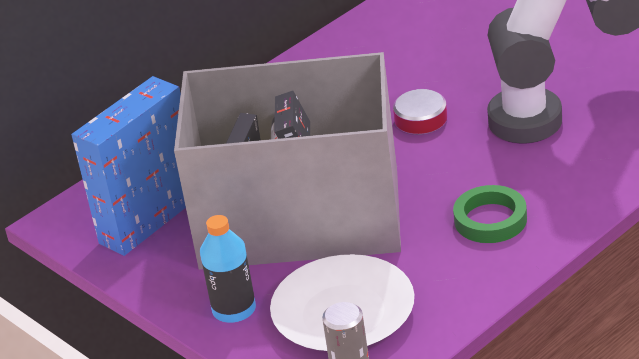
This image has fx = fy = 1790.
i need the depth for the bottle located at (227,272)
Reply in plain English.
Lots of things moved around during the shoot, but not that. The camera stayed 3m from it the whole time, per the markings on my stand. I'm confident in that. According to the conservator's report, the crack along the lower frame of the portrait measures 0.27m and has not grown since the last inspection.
That's 3m.
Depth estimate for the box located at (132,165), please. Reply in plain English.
The depth is 3.18m.
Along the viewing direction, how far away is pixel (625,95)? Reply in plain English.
3.46m.
